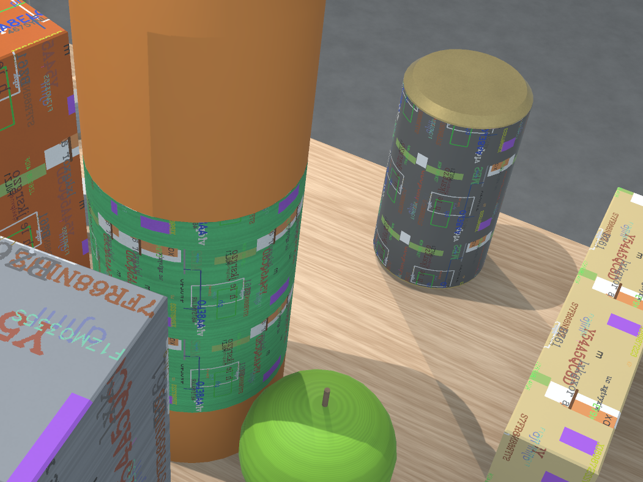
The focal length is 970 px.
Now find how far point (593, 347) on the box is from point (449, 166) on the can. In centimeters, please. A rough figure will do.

~12 cm

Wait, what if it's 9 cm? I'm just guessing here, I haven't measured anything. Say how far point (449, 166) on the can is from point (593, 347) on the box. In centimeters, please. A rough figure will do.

They're about 12 cm apart.

